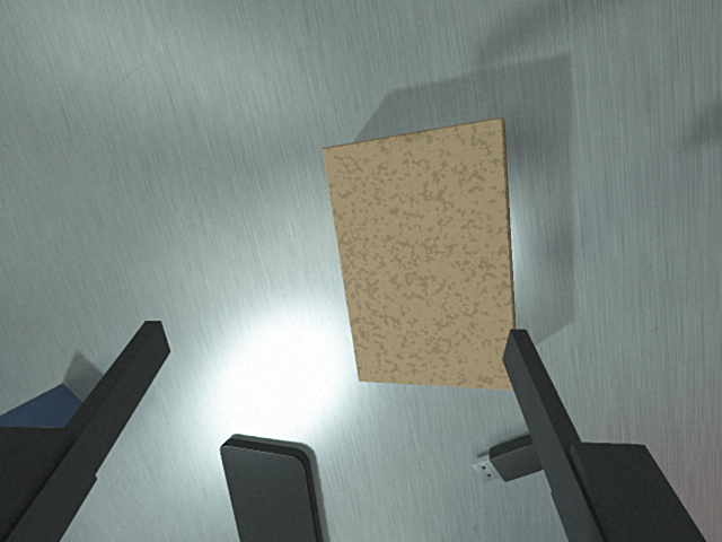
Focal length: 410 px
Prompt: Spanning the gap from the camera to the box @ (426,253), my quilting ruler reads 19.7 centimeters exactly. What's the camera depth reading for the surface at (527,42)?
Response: around 19.1 centimeters

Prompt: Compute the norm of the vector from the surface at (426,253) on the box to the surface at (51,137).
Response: around 30.3 centimeters

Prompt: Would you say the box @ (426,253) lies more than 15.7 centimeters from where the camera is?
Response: yes

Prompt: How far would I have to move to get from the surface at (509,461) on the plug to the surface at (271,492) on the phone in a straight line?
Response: around 18.6 centimeters

